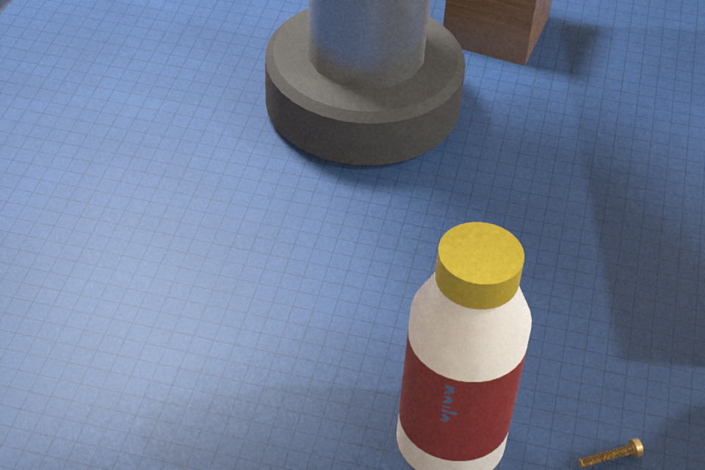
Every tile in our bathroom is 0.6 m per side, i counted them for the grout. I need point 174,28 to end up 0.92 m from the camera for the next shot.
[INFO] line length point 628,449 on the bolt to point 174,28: 0.349 m
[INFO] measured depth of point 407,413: 0.492 m
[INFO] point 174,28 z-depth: 0.705 m
